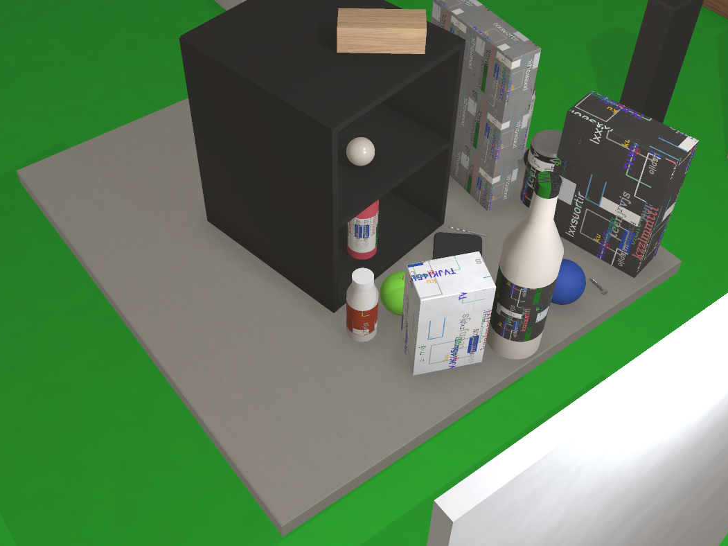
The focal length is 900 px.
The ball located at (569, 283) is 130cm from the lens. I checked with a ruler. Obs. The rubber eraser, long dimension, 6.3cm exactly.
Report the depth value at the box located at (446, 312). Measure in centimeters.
approximately 116.7 cm
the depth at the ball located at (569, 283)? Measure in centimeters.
130 cm
